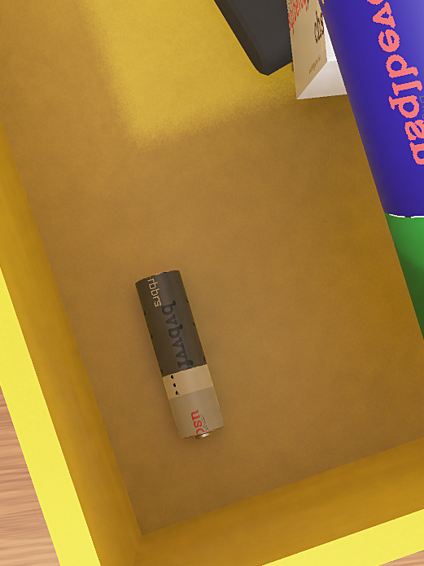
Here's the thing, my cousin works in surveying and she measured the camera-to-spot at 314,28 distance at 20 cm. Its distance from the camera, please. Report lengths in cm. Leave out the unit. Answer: 20
